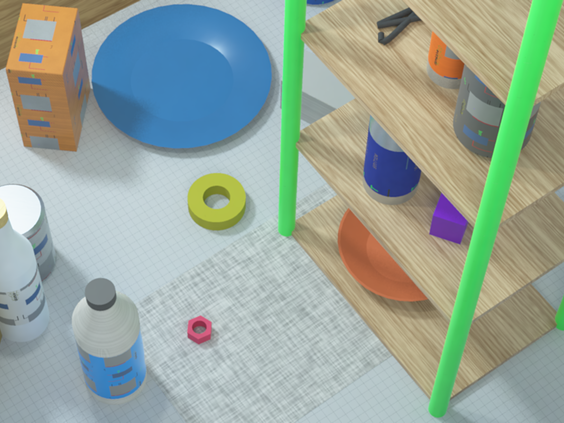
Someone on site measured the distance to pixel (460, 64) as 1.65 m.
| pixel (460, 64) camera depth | 1.65 m. |
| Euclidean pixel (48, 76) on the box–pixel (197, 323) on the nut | 0.41 m. |
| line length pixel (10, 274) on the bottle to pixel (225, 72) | 0.57 m. |
